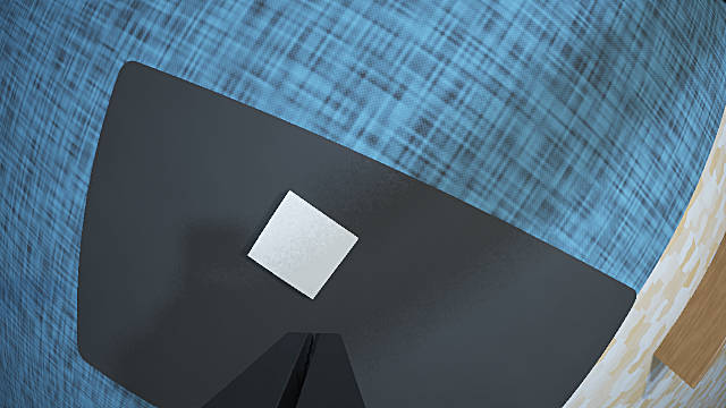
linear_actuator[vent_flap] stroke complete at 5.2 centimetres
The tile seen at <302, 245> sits 20.8 centimetres from the camera.
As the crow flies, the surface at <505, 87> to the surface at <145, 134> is 23.6 centimetres.
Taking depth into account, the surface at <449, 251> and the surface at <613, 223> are 13.3 centimetres apart.
